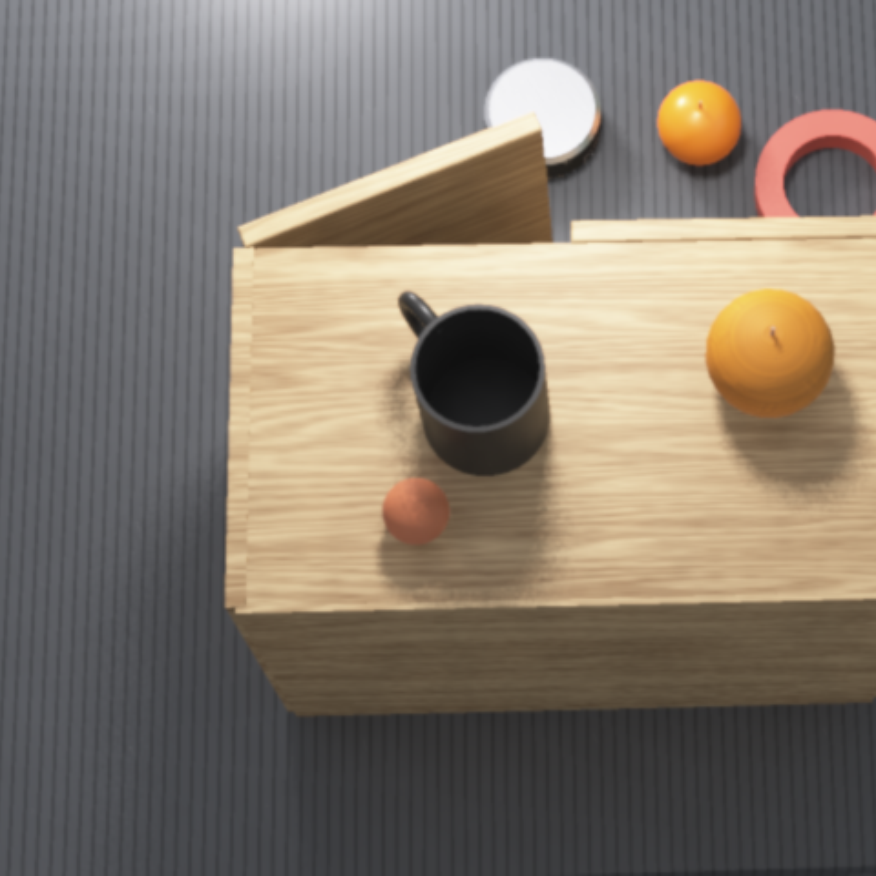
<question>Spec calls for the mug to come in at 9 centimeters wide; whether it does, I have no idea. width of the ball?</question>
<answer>4 centimeters</answer>
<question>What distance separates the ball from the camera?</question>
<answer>166 centimeters</answer>
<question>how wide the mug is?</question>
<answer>8 centimeters</answer>
